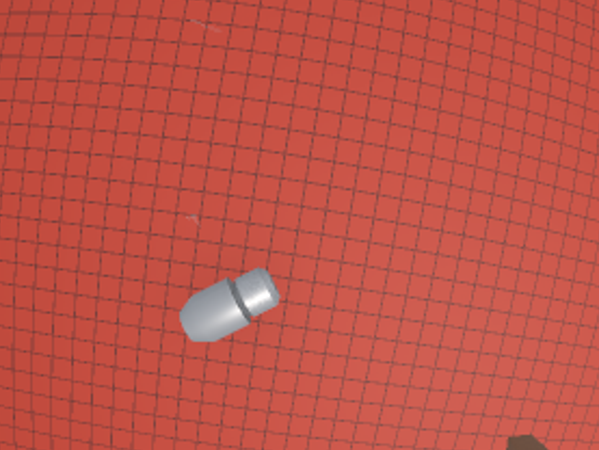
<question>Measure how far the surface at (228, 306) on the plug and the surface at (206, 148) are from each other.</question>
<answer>6cm.</answer>
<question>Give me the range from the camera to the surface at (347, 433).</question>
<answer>21.2cm.</answer>
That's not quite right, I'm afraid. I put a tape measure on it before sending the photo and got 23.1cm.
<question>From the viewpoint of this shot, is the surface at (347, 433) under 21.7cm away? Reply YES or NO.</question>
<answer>NO.</answer>
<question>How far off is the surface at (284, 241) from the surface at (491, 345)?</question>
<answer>10.5cm.</answer>
